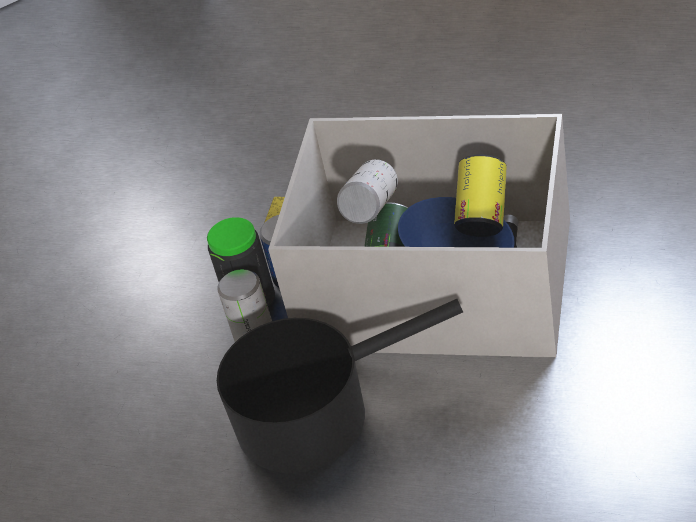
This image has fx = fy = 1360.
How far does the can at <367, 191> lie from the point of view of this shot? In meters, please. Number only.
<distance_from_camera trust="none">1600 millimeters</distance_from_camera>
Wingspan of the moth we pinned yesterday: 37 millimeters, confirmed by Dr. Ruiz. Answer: 2.01
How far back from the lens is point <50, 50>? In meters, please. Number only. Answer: 2.86
